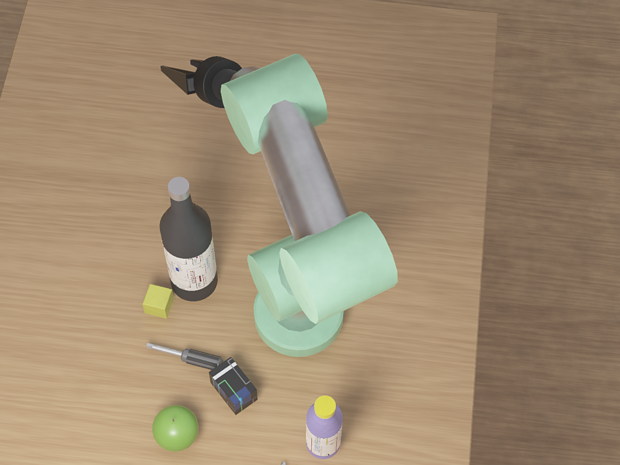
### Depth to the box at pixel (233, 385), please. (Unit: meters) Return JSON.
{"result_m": 1.92}

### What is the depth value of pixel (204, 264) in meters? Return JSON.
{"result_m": 1.94}

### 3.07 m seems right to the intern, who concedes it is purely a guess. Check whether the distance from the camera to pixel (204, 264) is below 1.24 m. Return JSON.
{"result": false}

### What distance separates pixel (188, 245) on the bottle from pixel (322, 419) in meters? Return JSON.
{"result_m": 0.32}

